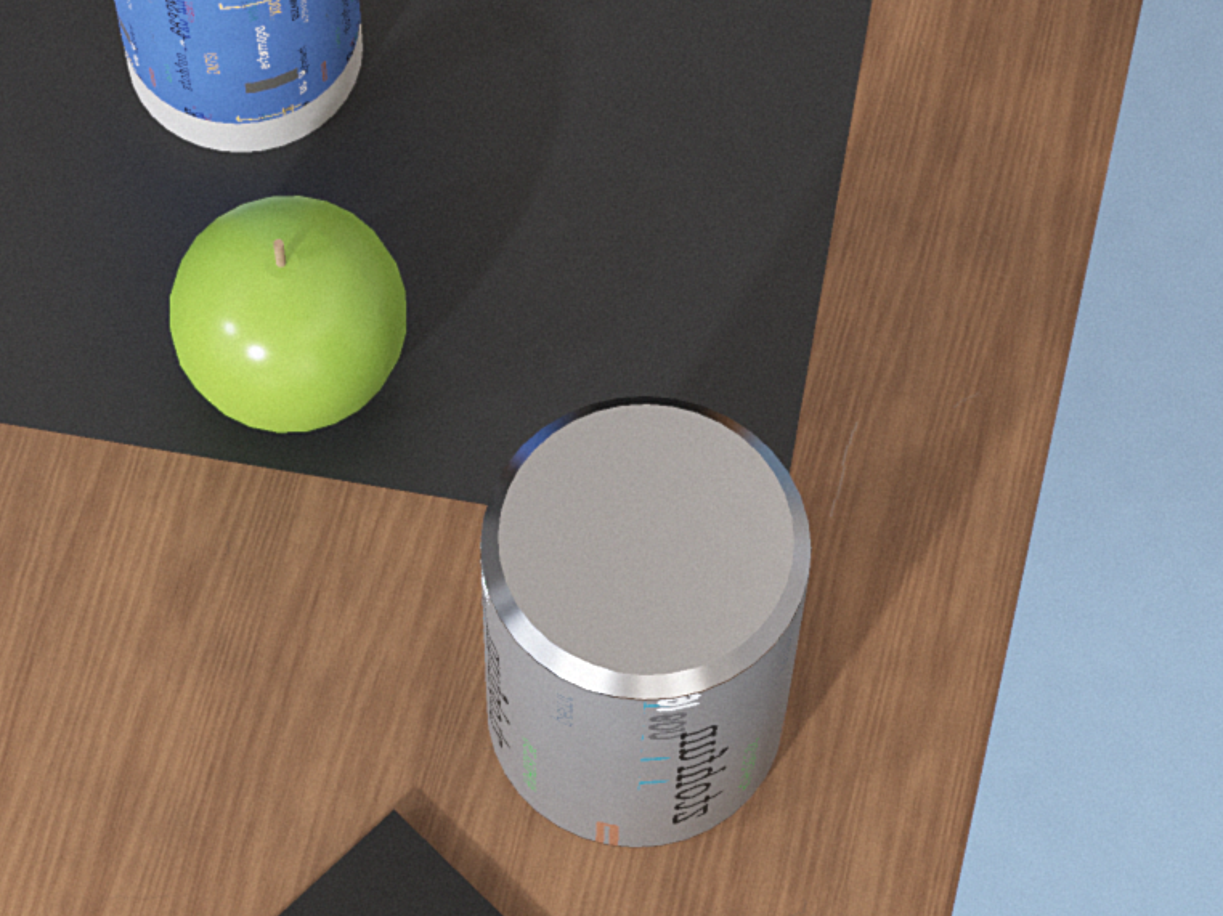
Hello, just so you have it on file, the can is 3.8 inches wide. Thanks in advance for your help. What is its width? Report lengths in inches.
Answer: 3.8 inches
